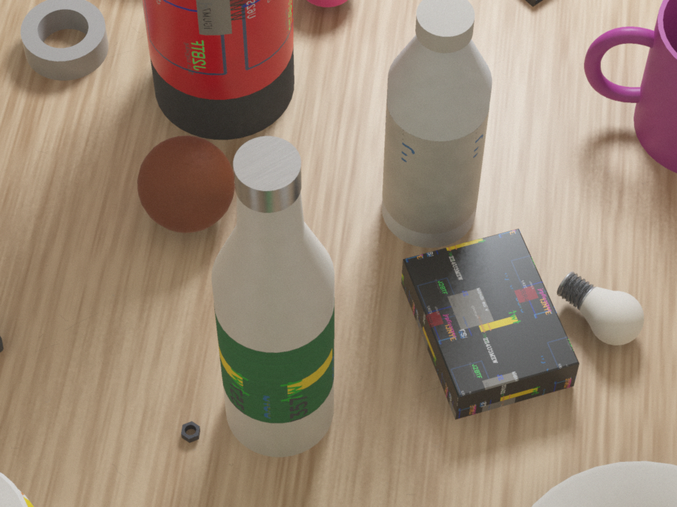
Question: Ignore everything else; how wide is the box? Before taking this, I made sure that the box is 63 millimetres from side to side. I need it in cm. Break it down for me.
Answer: Physical size = 6.3 cm, as given
No estimate is needed, so the answer is 6.3 cm.
